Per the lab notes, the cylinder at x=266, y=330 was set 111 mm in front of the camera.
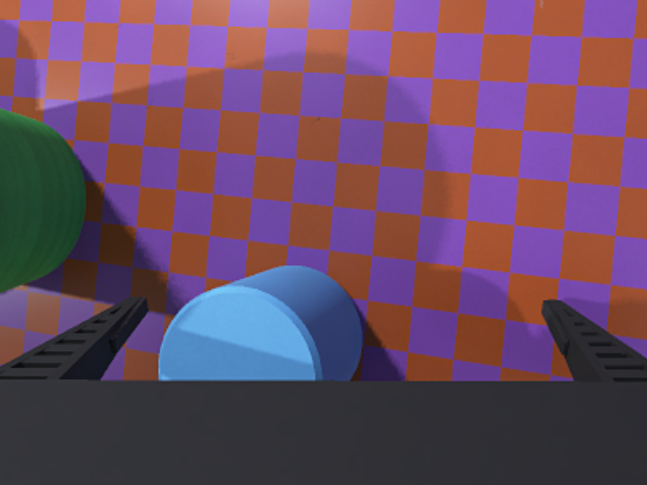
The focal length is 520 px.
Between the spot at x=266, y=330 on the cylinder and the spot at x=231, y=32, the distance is 84 mm.
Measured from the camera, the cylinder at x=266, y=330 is 111 mm away.
